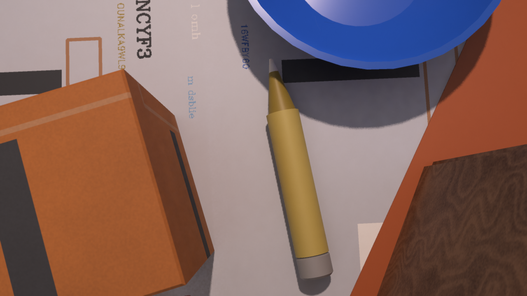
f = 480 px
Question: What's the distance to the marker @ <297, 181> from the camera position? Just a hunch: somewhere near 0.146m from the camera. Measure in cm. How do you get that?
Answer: Physical size ~ 9.6 cm
Edges: (270, 58), (317, 279)
Size in pixels = sqrt((317 - 270)**2 + (279 - 58)**2) = 226 px
Distance from the camera = focal length * physical size / size in pixels = 480 * 9.6 / 226 = 20.4 cm
